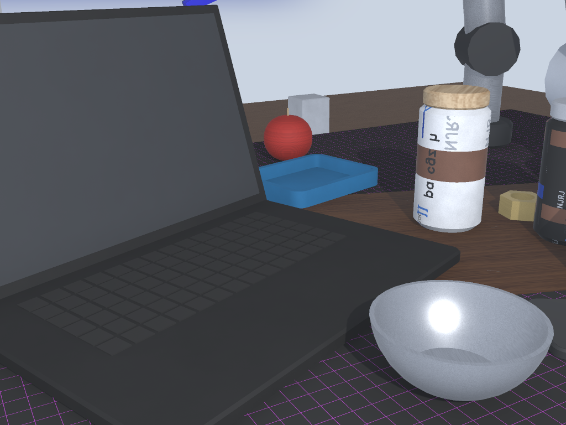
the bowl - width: 3.8 inches
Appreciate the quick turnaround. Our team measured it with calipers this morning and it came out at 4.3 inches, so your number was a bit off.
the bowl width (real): 4.3 inches
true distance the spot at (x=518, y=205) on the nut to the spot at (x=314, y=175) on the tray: 11.5 inches
